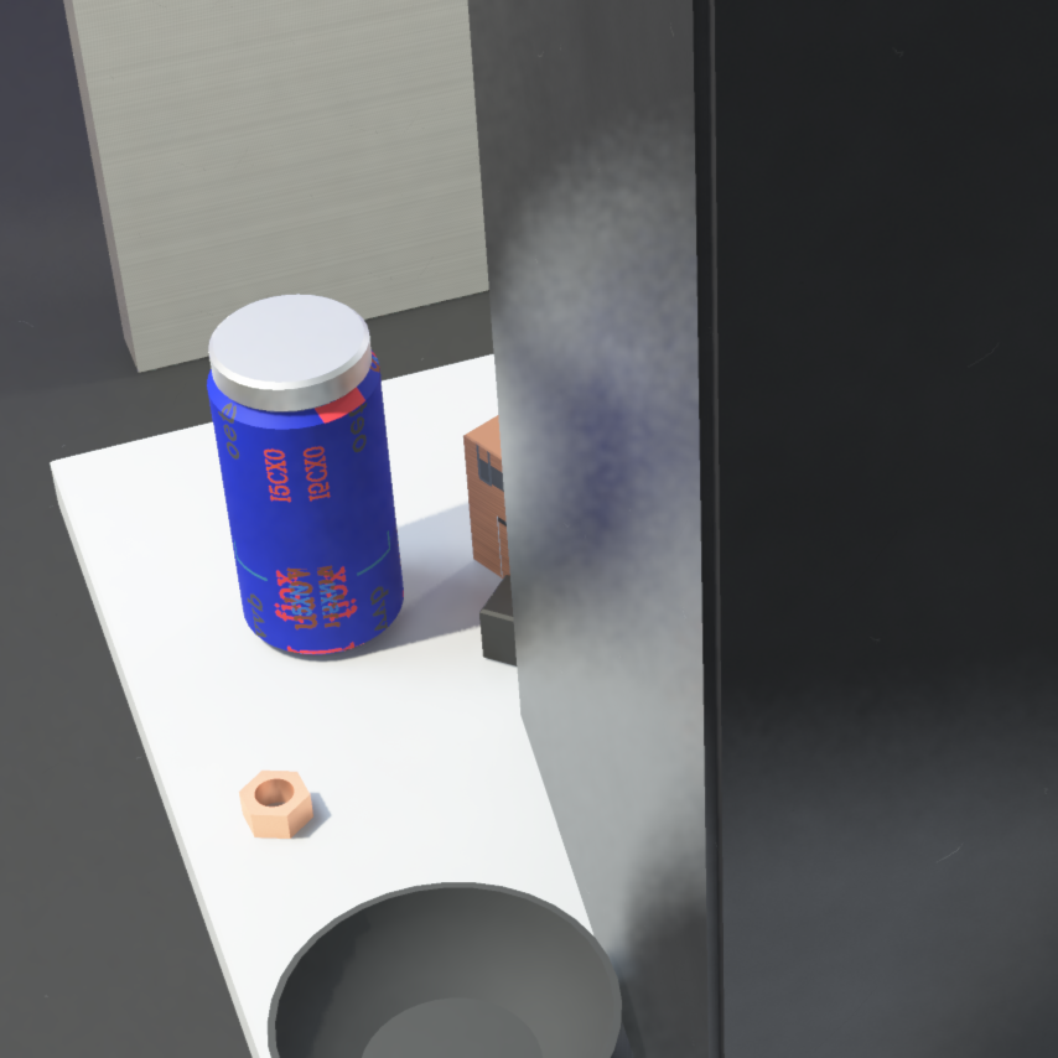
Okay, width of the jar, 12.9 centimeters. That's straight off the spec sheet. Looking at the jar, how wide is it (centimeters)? 12.9 cm.
